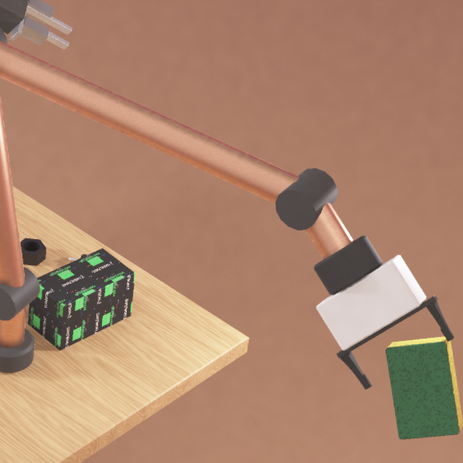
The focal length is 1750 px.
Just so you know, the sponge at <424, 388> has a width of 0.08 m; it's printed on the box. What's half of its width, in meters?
0.04 m
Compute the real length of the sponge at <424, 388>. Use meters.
around 0.12 m
